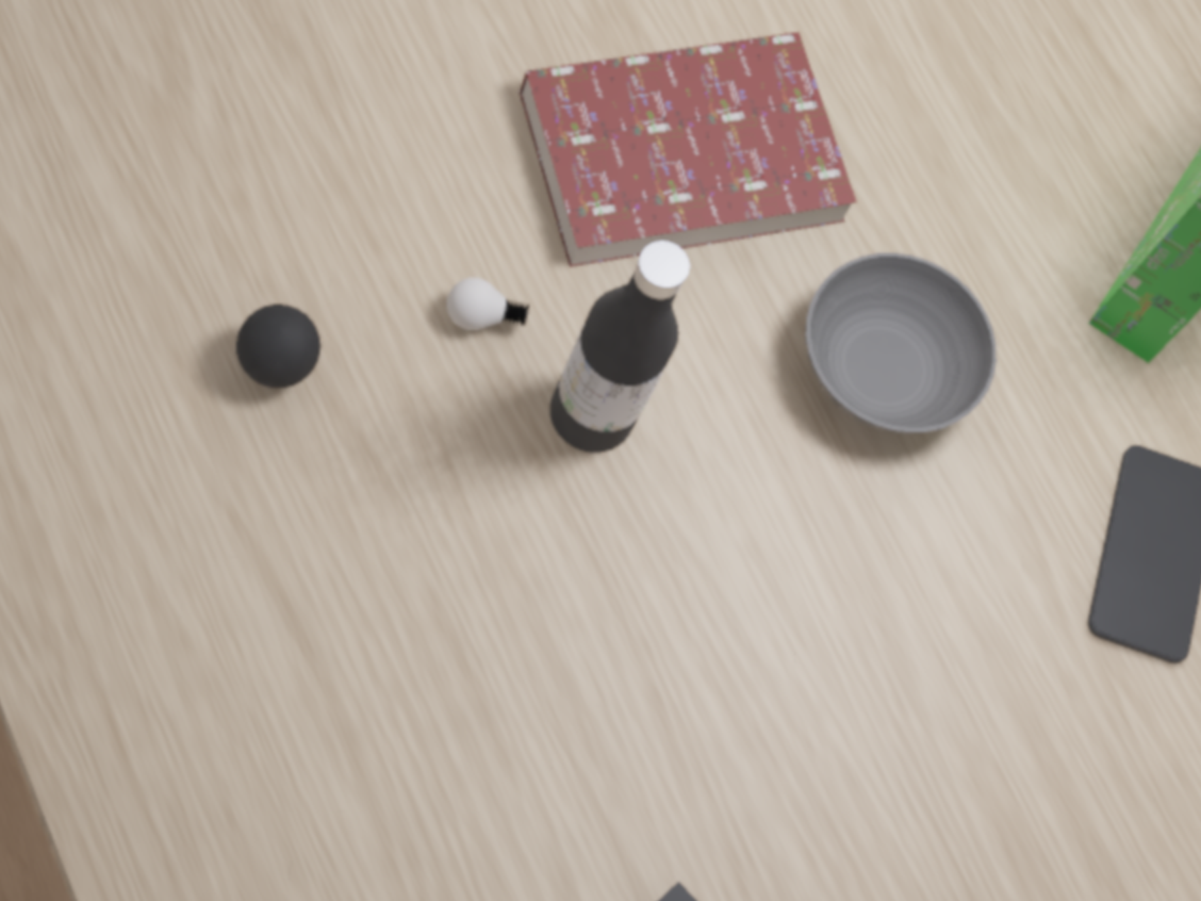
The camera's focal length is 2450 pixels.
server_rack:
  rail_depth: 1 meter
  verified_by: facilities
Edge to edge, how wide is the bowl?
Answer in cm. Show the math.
Depth ≈ 170.8 cm
Edge pixels: (807, 343), (994, 343)
Apparent size = 994 - 807 = 187 px
Actual size = depth * apparent size / focal length = 170.8 * 187 / 2450 = 13.0 cm
